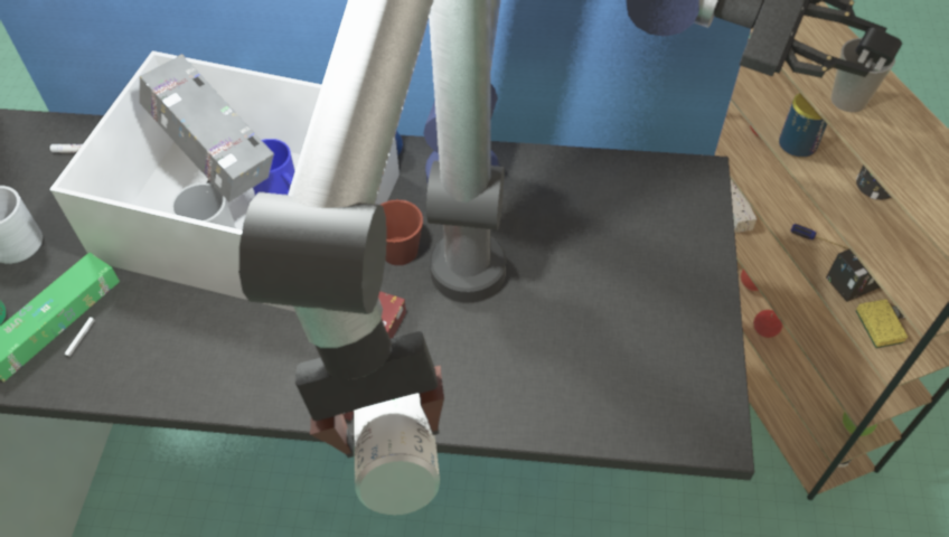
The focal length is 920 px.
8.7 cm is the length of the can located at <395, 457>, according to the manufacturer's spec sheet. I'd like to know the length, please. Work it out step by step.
Actual span = 8.7 cm (from the question)
No estimate is needed, so the answer is 8.7 cm.
